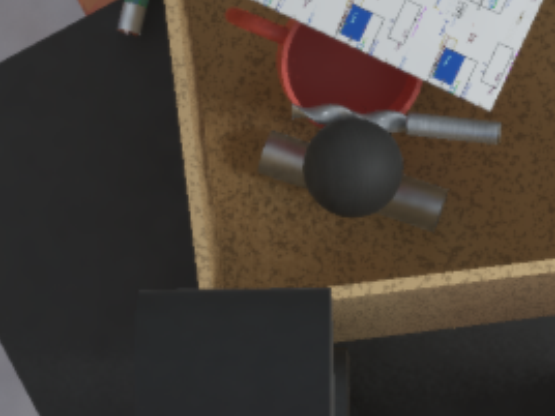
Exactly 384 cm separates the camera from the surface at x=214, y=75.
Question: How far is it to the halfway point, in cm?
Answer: Going by the figure you gave, it's 192 cm.

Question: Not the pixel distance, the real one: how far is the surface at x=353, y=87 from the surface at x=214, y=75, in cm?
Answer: I get 12 cm.

